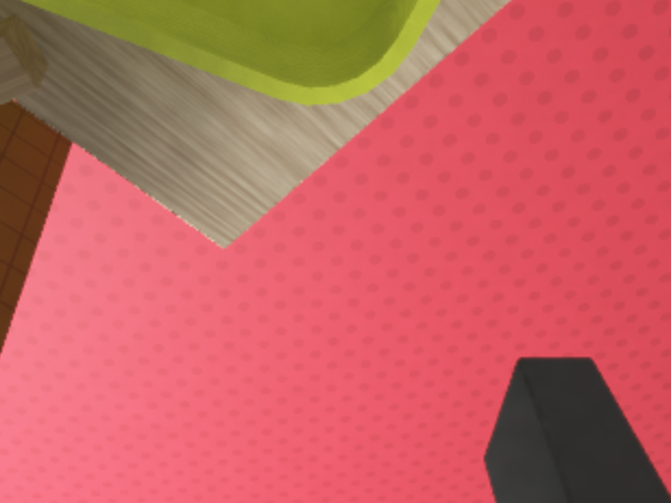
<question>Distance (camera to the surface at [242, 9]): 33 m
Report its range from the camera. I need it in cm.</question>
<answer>About 32.8 centimetres, going by the photo. Is 33 m a typo?</answer>
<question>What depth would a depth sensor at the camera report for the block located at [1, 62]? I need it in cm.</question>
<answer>30.7 centimetres</answer>
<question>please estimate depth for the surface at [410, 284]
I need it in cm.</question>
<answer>128.6 centimetres</answer>
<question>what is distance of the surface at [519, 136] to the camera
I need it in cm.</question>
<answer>112.4 centimetres</answer>
